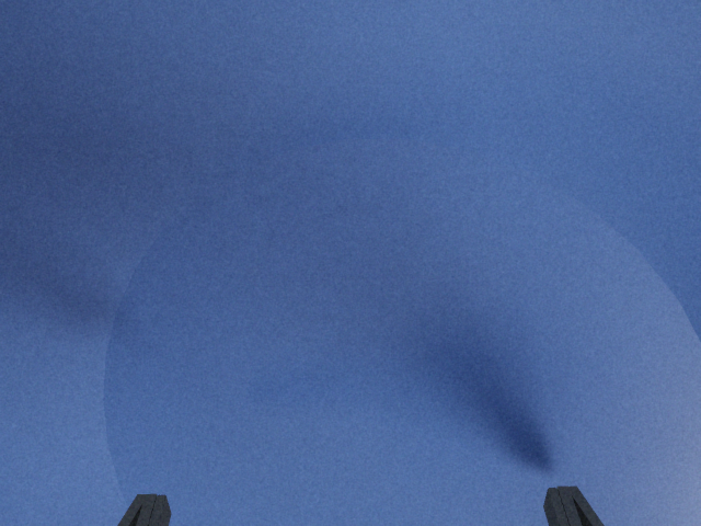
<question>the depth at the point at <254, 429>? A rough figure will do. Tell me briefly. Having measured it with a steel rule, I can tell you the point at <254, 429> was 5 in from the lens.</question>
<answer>5 in from the camera.</answer>
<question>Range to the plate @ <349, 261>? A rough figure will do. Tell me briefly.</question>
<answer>That's 4 in.</answer>
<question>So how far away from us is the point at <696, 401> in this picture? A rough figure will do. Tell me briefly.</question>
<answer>4 in.</answer>
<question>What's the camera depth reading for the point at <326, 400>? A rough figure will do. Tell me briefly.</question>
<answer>The depth is 5 in.</answer>
